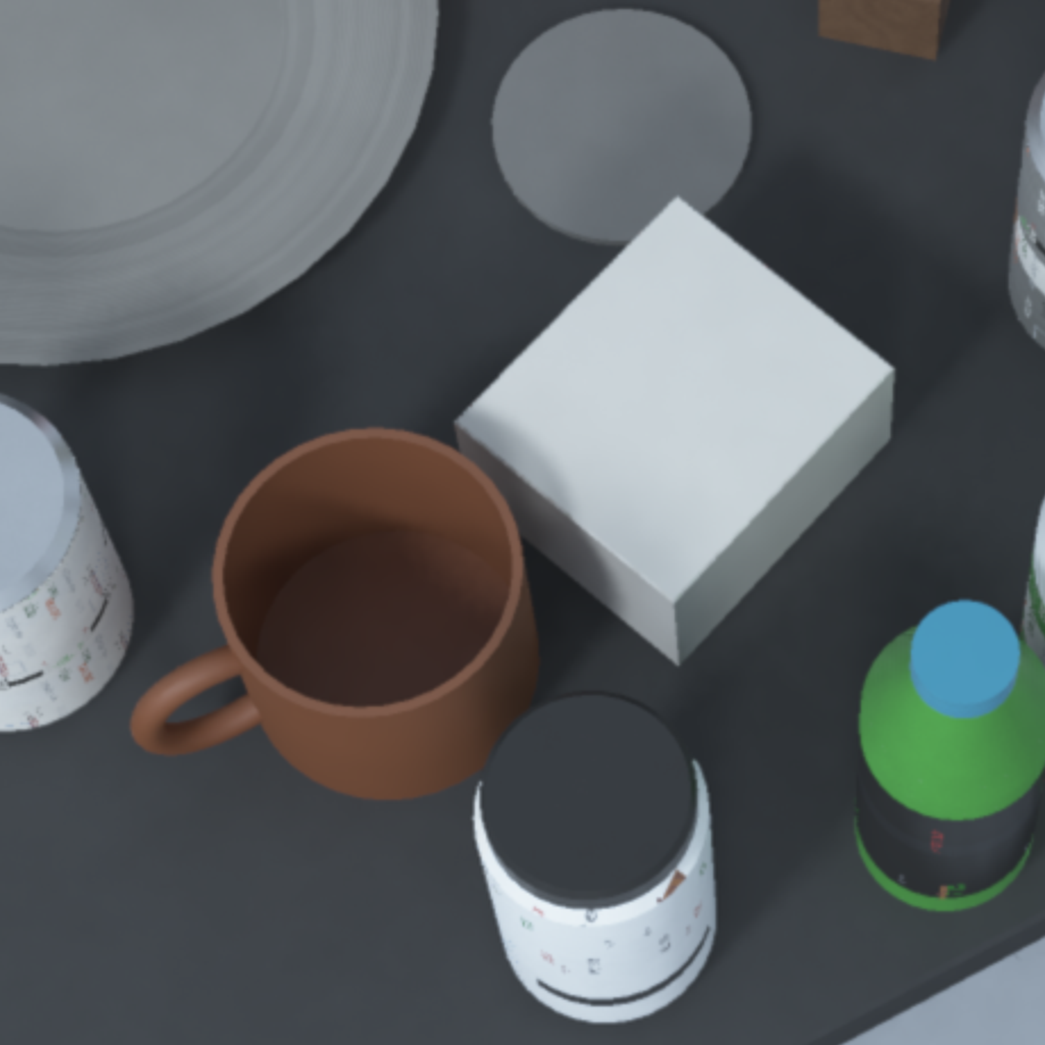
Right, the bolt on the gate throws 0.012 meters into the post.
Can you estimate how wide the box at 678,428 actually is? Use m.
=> Roughly 0.116 meters
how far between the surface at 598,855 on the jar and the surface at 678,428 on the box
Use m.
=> Roughly 0.178 meters
